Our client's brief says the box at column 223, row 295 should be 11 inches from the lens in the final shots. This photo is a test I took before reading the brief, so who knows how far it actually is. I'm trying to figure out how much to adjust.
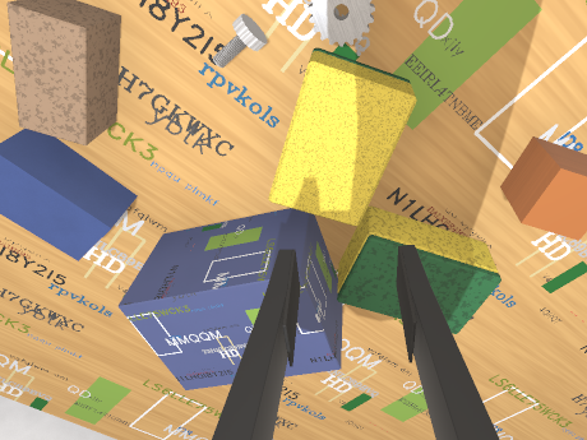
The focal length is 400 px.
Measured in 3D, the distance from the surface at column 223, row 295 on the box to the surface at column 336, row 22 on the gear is 6.6 inches.
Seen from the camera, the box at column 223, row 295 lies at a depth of 9.9 inches.
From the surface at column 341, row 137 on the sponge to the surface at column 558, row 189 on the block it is 5 inches.
